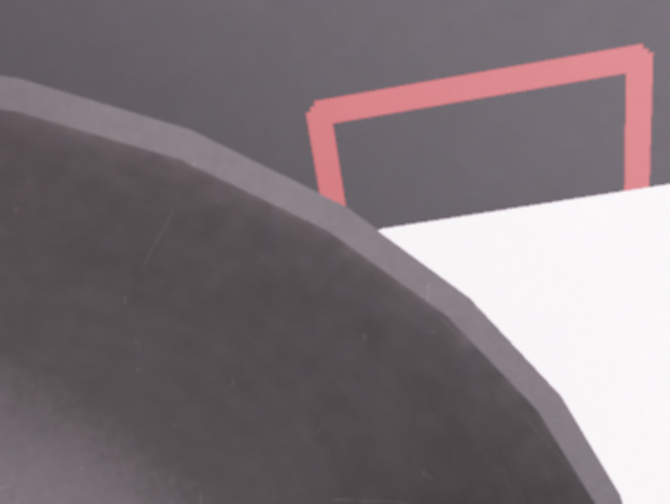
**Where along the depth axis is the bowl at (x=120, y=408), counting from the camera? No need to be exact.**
0.13 m

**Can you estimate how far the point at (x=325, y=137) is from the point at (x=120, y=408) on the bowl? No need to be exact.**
0.06 m

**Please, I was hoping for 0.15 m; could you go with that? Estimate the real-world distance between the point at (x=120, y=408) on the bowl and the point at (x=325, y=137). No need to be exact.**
0.06 m

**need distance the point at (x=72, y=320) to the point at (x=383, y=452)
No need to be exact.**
0.06 m

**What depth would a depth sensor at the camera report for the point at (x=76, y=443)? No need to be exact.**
0.13 m

